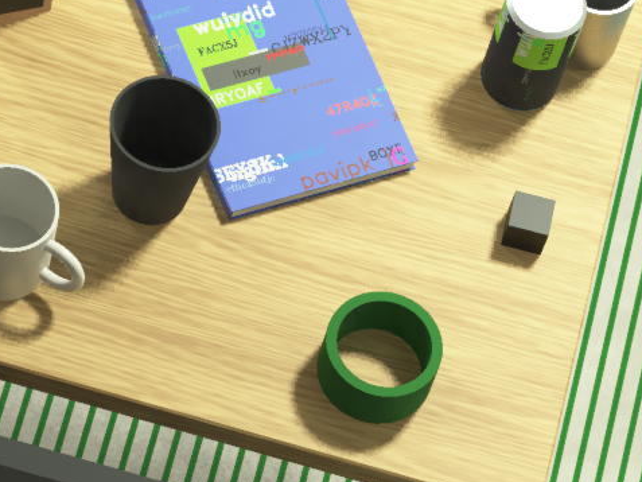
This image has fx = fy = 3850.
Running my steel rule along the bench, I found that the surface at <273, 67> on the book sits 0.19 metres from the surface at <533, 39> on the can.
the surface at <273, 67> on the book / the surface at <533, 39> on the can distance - 0.19 metres.
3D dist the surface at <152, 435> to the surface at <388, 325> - 0.85 metres.
